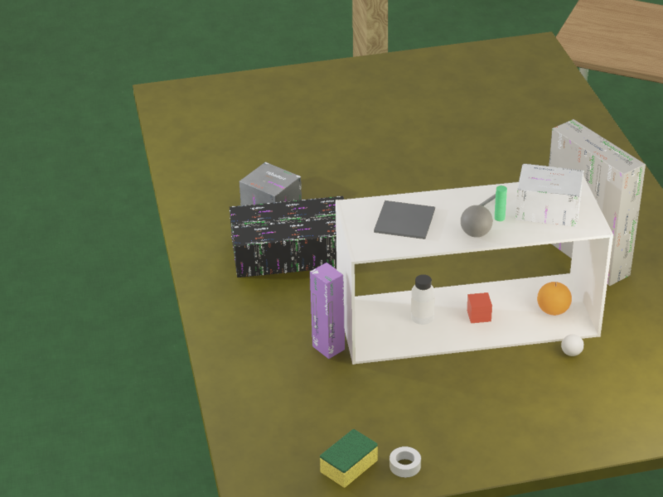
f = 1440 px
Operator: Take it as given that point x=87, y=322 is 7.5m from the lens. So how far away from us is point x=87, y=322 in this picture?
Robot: 7.5m
